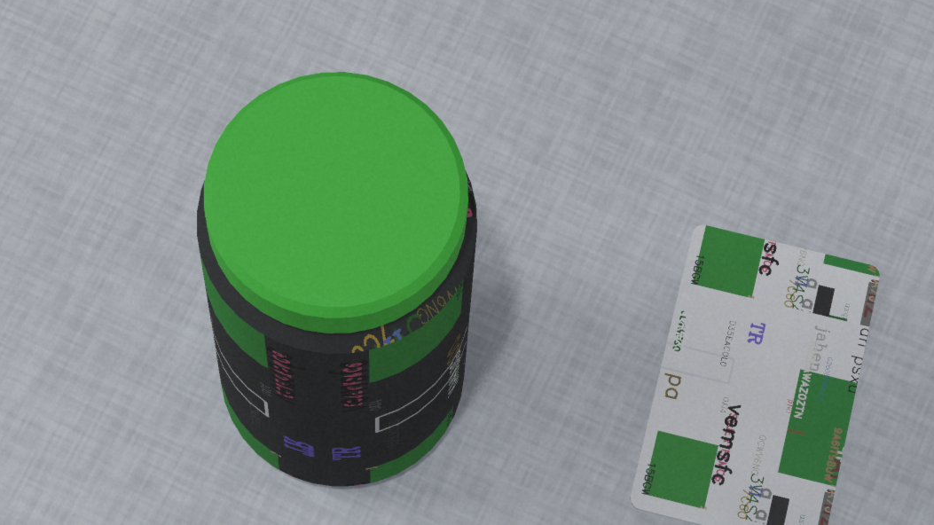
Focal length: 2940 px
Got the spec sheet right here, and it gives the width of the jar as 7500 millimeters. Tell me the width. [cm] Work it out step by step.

7500 millimeters can't be right, so I'll go by the picture.
Distance from the camera ≈ 70.4 cm
Edges: (204, 279), (472, 279)
Size in the image = 472 - 204 = 268 px
Actual size = distance from the camera * size in the image / focal length = 70.4 * 268 / 2940 = 6.4 cm
